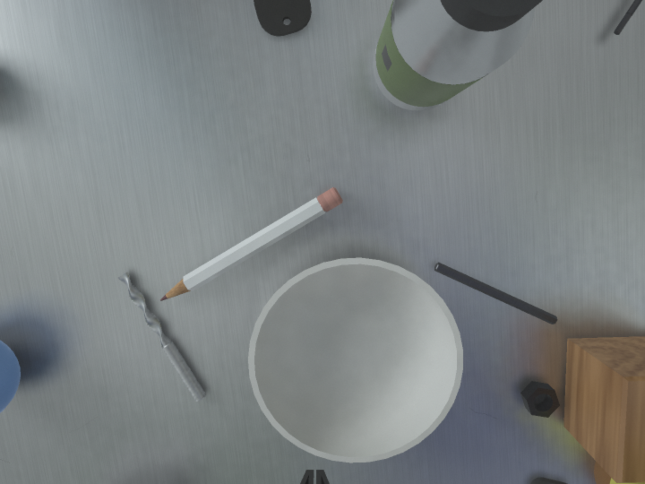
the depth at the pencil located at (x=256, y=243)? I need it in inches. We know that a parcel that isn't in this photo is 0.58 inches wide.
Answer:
Around 9.5 inches
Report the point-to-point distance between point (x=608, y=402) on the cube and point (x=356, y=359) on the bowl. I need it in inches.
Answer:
Around 4.8 inches
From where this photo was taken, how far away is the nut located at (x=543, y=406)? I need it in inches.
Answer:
Around 10.1 inches
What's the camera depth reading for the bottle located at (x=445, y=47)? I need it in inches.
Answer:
Around 5.7 inches
